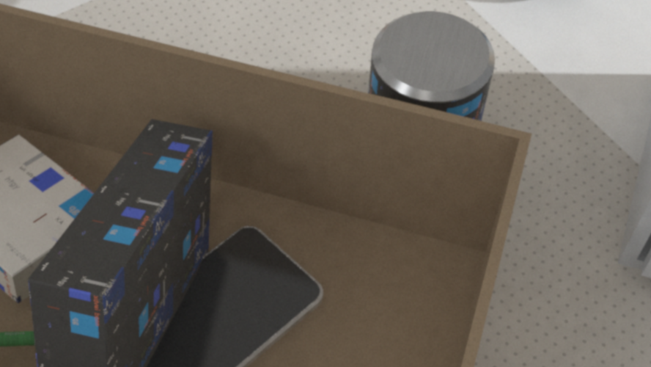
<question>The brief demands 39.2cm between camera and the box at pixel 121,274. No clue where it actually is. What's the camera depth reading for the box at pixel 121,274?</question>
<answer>45.3cm</answer>
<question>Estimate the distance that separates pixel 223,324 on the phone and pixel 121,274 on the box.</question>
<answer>13.8cm</answer>
